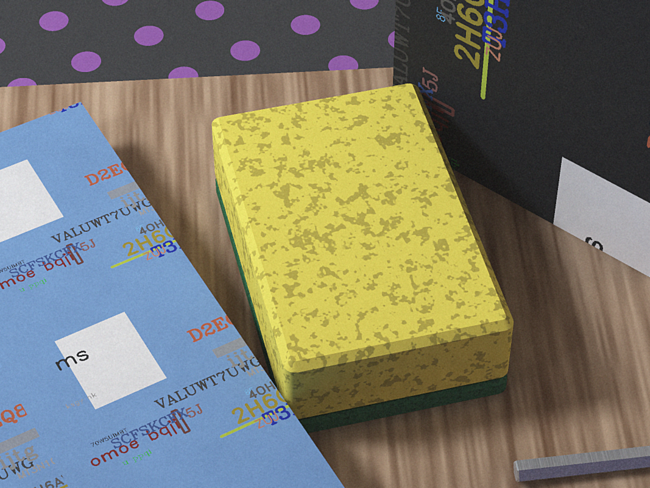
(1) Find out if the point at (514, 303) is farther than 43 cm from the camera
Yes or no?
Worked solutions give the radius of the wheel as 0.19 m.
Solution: yes
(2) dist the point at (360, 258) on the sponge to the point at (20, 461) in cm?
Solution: approximately 10 cm
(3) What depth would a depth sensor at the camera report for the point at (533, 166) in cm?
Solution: approximately 52.3 cm
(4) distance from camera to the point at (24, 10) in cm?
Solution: approximately 59.7 cm
